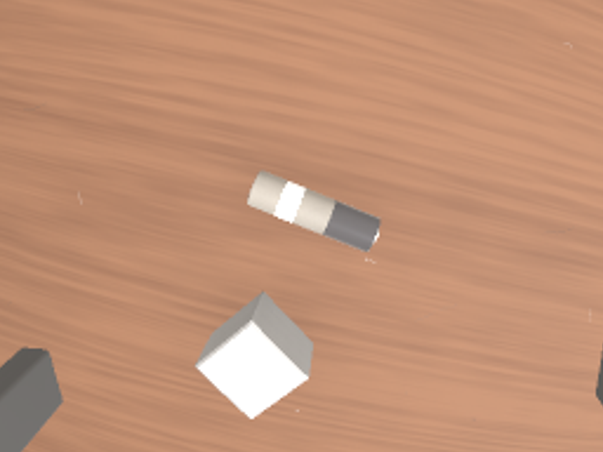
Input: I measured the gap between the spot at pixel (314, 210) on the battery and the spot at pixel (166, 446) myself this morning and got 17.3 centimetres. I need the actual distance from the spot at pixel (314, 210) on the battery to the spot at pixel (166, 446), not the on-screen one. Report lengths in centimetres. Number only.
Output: 17.3
